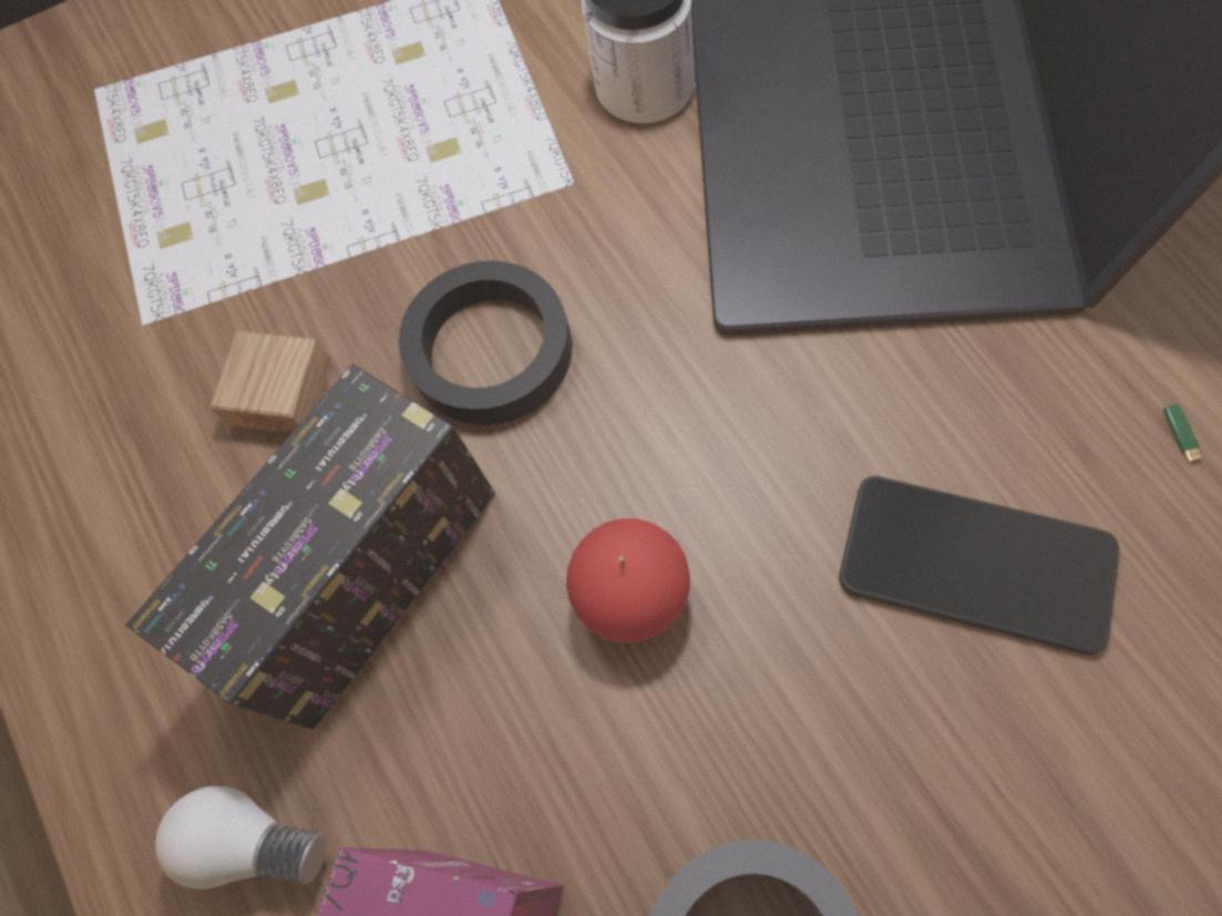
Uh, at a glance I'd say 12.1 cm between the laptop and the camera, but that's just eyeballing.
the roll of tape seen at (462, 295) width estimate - 10.2 cm
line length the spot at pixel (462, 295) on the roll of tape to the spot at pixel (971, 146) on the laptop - 35.4 cm
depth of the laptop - 66.7 cm
